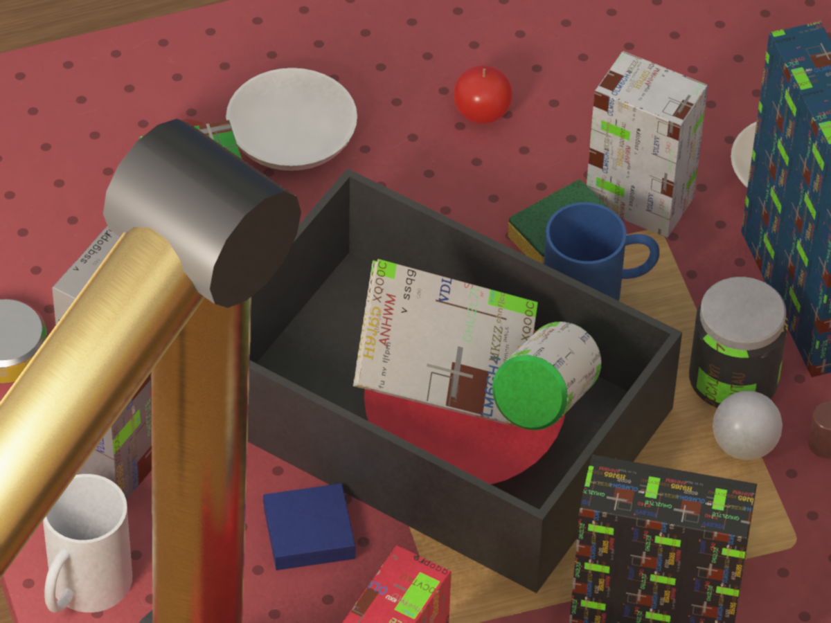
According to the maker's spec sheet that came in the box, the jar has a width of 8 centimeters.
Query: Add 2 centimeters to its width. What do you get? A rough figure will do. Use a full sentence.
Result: Going by the figure you gave, it's 10 centimeters.
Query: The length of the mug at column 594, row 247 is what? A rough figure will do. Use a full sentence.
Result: Along its longest axis, the mug at column 594, row 247 measures 11 centimeters.
